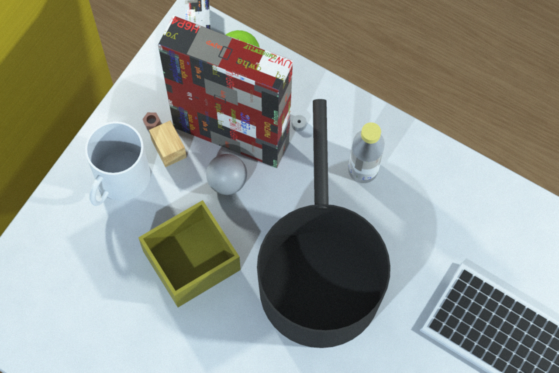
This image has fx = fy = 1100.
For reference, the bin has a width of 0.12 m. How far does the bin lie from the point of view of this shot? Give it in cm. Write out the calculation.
True size = 12.0 cm (from the question)
Endpoints: (156, 273), (224, 232)
Size in pixels = sqrt((224 - 156)^2 + (273 - 232)^2) = 79 px
Distance from the camera = focal length * true size / size in pixels = 1100 * 12.0 / 79 = 167.1 cm
